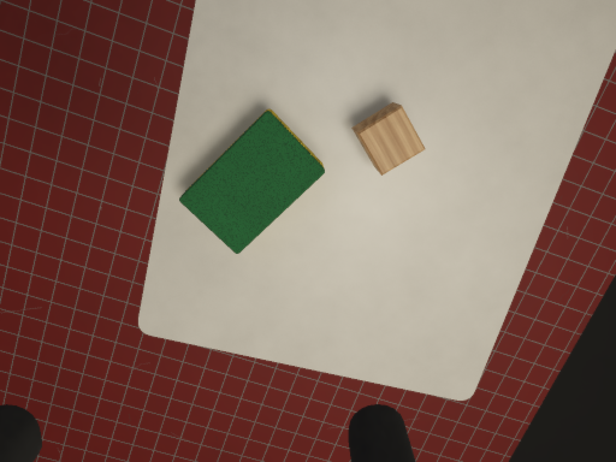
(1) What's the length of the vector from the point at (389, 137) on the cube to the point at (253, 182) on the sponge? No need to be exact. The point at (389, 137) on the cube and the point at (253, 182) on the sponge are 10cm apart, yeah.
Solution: 10cm.
